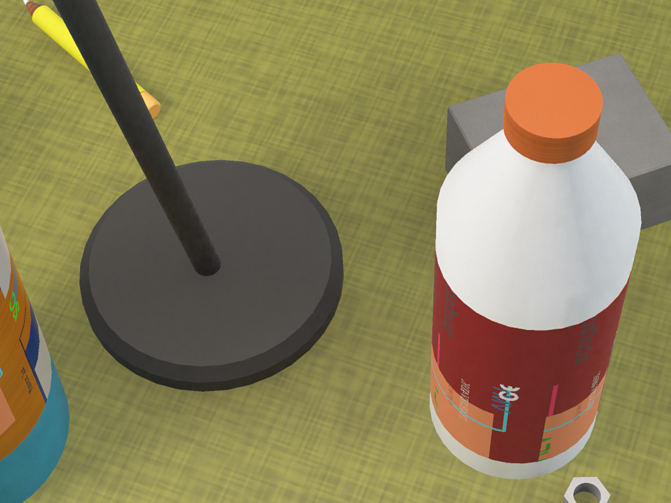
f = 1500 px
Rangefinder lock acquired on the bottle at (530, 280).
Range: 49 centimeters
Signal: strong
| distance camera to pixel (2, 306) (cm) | 52.7 |
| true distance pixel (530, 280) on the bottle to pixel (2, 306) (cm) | 18.4 |
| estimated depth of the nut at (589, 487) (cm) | 60.1 |
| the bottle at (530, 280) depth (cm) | 49 |
